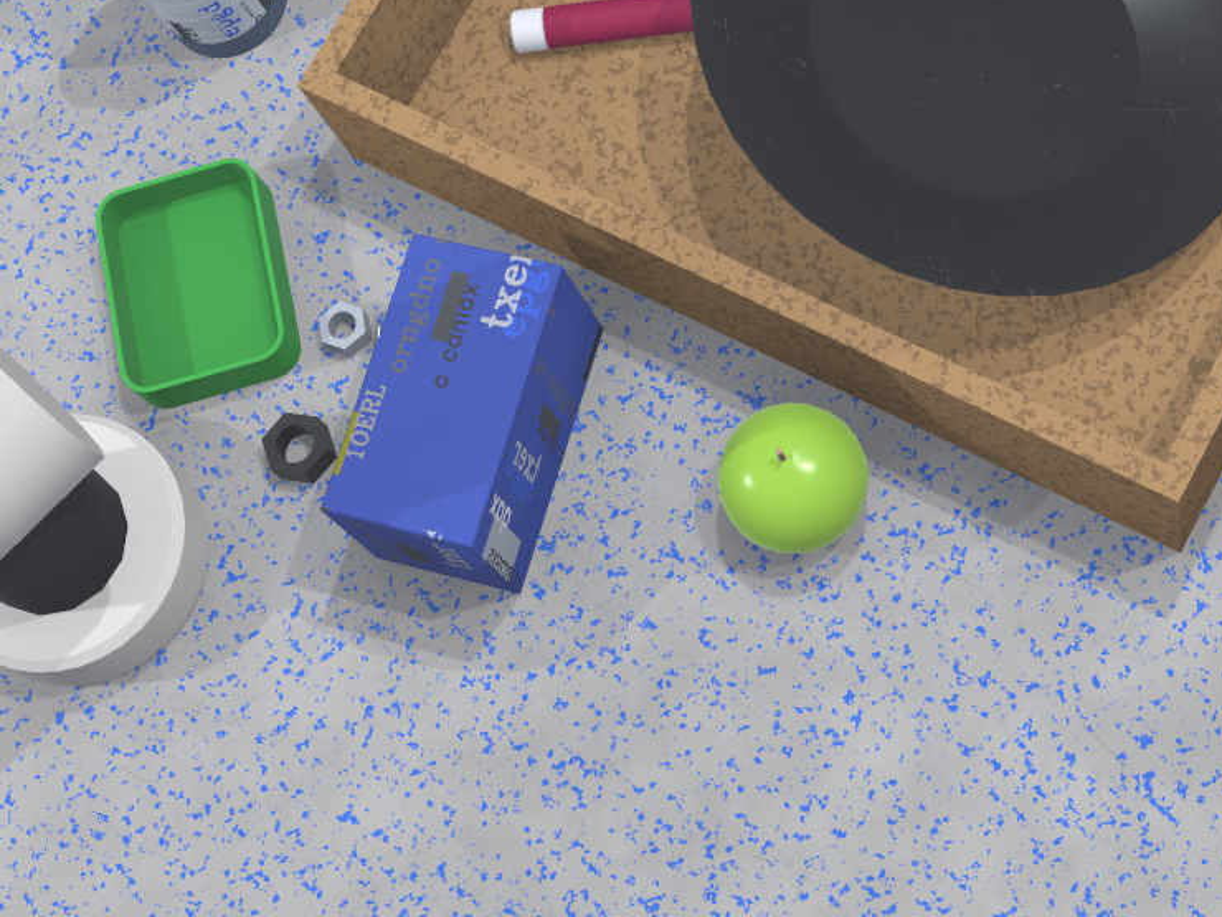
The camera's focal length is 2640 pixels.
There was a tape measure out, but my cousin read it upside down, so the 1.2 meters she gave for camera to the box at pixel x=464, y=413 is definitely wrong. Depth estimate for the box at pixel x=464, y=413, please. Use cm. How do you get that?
True span ≈ 13.5 cm
Edge pixels: (415, 567), (513, 255)
Span in the image = √((513 - 415)² + (567 - 255)²) = 327 px
Distance = focal length × true span / span in the image = 2640 × 13.5 / 327 = 109.0 cm
